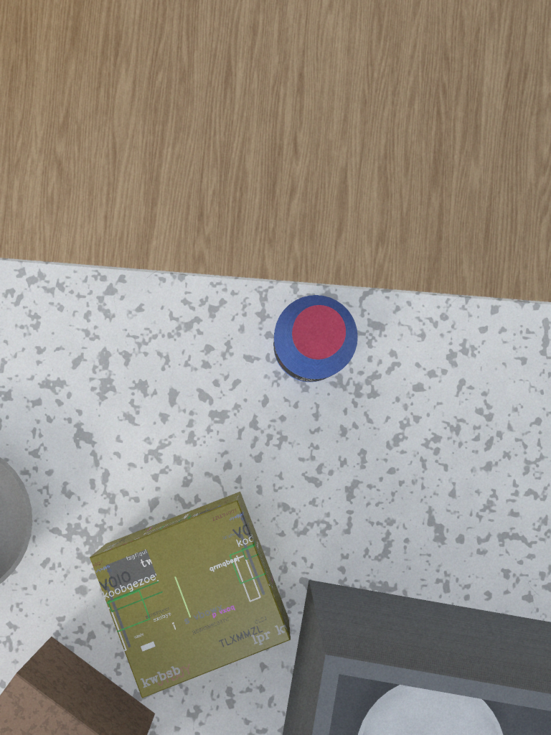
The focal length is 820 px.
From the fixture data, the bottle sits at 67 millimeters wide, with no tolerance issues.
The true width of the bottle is 67 millimeters.
